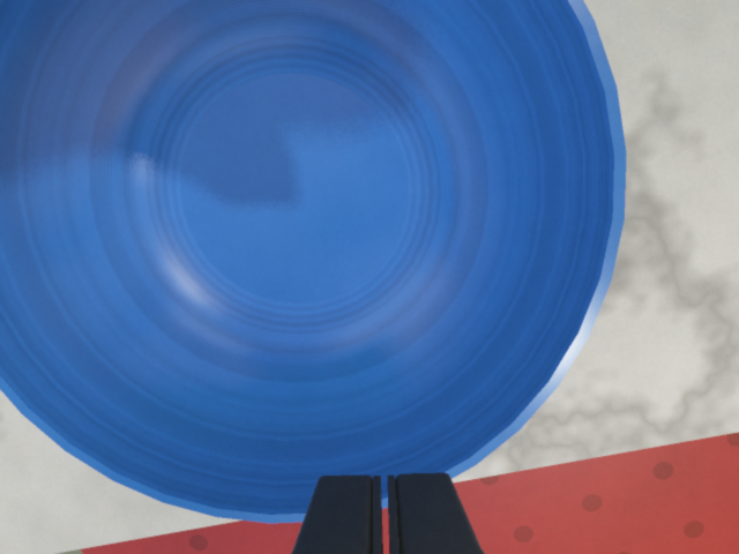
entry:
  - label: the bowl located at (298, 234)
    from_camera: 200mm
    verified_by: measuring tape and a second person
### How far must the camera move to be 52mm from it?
Going by the figure you gave, it's 148mm.

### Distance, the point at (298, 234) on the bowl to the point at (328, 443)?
I get 72mm.

